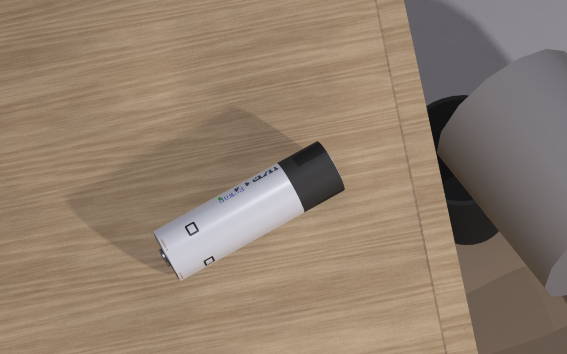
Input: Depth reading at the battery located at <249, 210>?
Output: The depth is 0.588 m.
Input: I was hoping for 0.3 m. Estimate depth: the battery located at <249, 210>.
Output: Estimated at 0.588 m.
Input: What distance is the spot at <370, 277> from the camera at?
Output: Estimated at 0.592 m.
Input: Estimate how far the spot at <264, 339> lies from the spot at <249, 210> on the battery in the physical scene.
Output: Just about 0.047 m.
